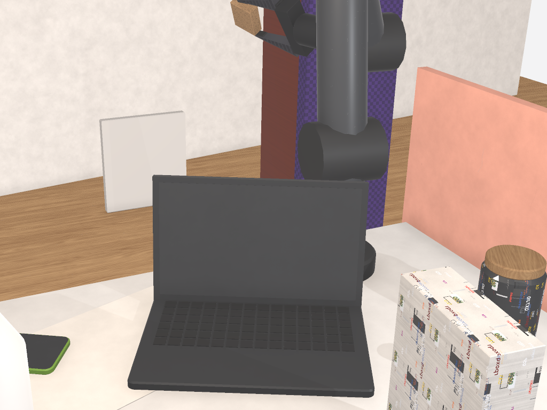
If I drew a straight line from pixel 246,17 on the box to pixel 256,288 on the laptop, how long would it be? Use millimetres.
611 millimeters
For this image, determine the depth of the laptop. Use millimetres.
1088 millimeters
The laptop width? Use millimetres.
300 millimeters
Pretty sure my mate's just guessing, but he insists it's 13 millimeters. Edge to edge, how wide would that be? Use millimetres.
300 millimeters
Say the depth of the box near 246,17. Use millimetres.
1462 millimeters
